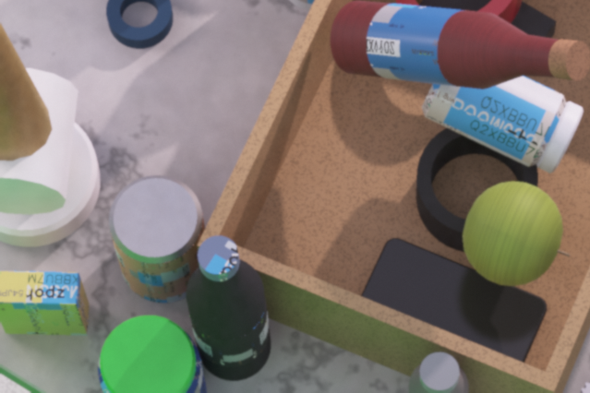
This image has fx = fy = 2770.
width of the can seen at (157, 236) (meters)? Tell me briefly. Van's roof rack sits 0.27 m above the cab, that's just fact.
Roughly 0.07 m.

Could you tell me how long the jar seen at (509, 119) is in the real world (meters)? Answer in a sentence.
I'd say 0.1 m.

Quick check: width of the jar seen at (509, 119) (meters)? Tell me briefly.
Looks like 0.06 m.

